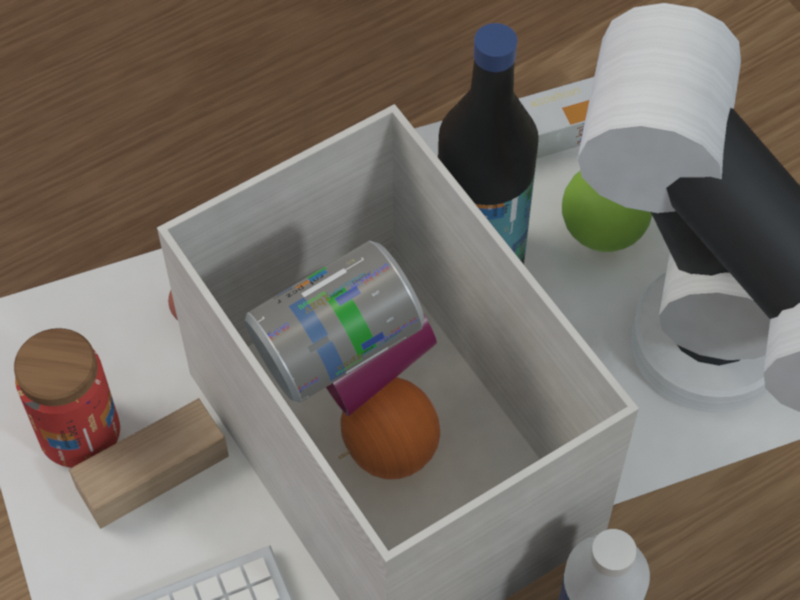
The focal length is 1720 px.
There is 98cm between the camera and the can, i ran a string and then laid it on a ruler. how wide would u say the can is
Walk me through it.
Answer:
Depth = 98.0 cm (from the question)
Endpoints: (309, 276), (362, 364)
Span in the image = √((362 − 309)² + (364 − 276)²) = 103 px
Actual span = depth × span in the image ÷ focal length = 98.0 × 103 ÷ 1720 = 5.9 cm
